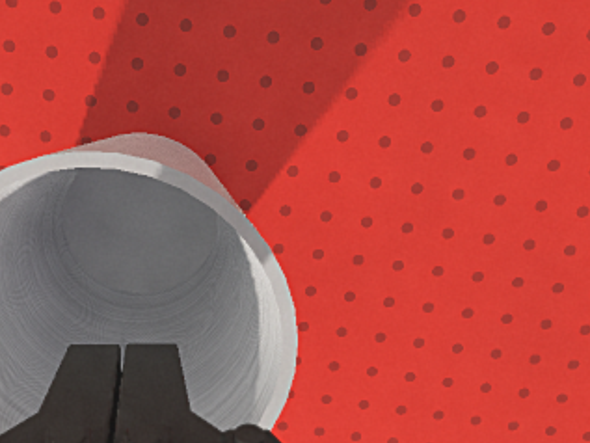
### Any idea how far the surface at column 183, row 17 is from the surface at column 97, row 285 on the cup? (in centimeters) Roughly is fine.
9

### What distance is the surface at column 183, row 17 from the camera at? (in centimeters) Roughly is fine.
19

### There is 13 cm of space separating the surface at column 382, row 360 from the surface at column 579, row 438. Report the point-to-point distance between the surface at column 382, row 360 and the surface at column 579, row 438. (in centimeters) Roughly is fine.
13

